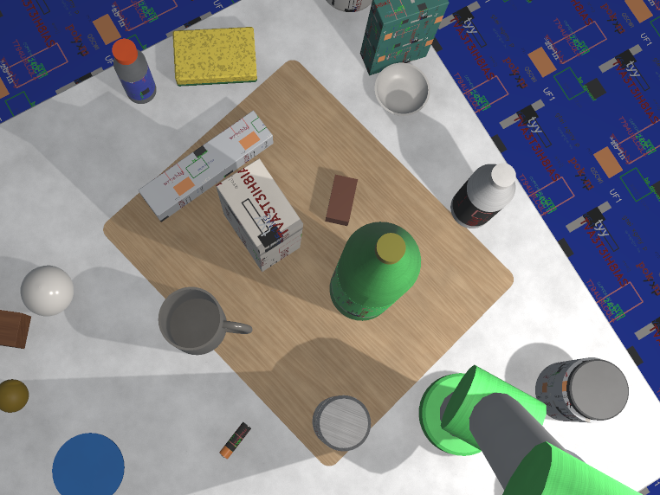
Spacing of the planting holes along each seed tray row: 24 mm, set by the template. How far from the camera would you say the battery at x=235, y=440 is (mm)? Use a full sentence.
The battery at x=235, y=440 is at a depth of 1099 mm.
